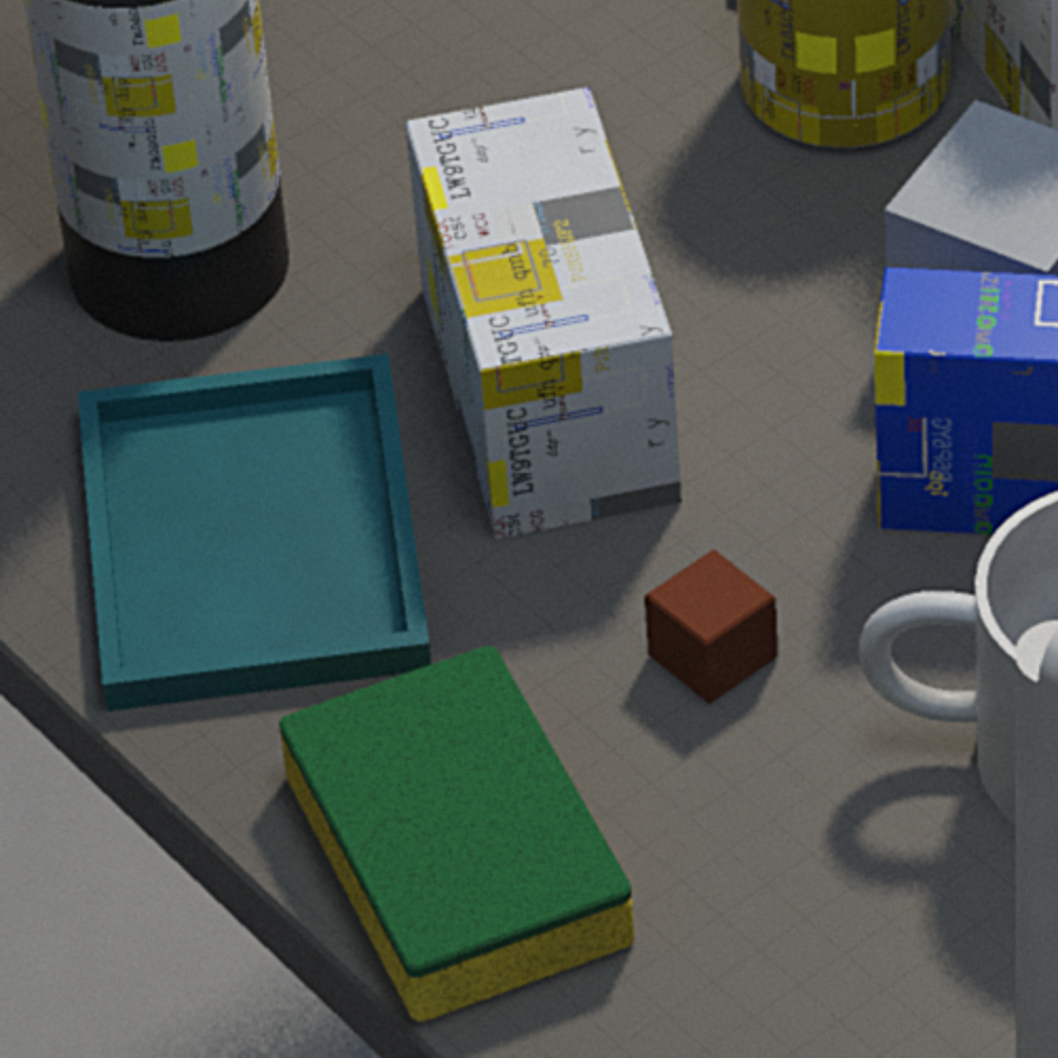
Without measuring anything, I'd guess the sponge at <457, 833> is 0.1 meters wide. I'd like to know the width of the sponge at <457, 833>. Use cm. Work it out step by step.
Distance from the camera ≈ 179.4 cm
Endpoints: (344, 889), (567, 773)
Size in the image = √((567 - 344)² + (889 - 773)²) = 251 px
Focal length ≈ 5830 px
Physical size = distance from the camera × size in the image / focal length = 179.4 × 251 / 5830 = 7.7 cm
